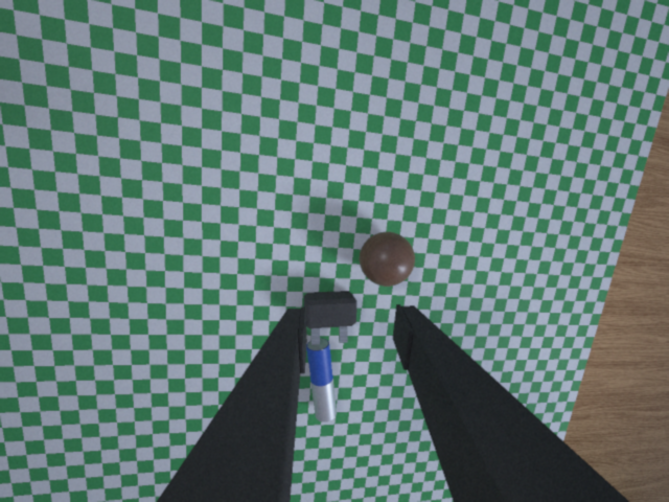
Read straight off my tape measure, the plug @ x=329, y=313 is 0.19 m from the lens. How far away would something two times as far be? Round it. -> 0.38 m.
